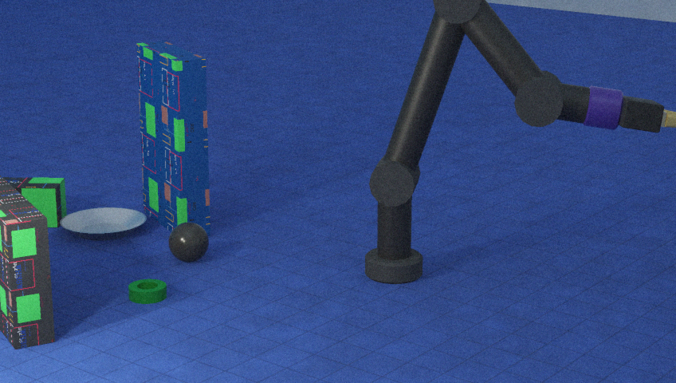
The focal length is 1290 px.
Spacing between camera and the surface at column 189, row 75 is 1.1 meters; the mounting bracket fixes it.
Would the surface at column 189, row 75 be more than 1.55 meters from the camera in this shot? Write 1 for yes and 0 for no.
0
